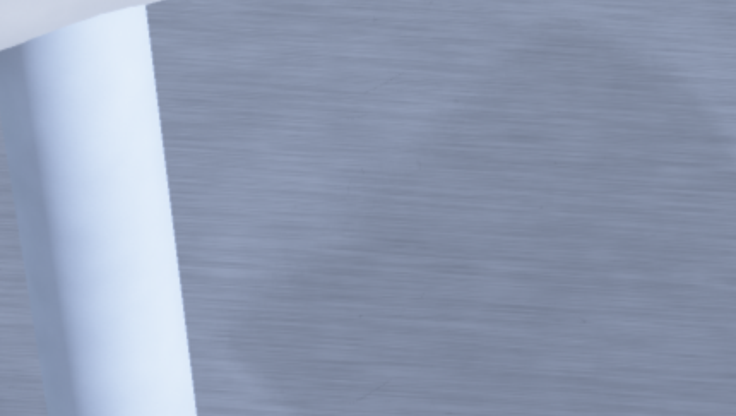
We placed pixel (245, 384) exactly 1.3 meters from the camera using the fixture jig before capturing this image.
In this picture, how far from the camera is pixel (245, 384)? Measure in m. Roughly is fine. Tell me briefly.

Pixel (245, 384) sits 1.3 meters from the camera.

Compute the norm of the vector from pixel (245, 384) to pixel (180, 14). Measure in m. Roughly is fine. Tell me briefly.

The segment joining pixel (245, 384) and pixel (180, 14) has a length of 0.2 meters.

